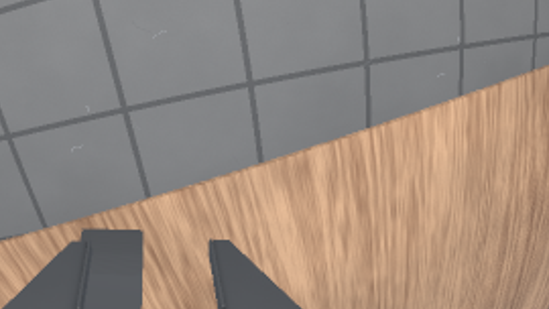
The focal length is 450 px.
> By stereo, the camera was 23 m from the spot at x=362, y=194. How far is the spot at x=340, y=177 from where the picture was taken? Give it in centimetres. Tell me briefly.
22 cm.
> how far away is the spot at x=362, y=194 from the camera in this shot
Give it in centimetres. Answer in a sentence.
About 22.9 cm, going by the photo. Is 23 m a typo?
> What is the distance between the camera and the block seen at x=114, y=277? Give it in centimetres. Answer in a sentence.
It's 17.6 cm away.
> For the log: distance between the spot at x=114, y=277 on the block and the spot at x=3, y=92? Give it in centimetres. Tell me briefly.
About 9.3 cm apart.
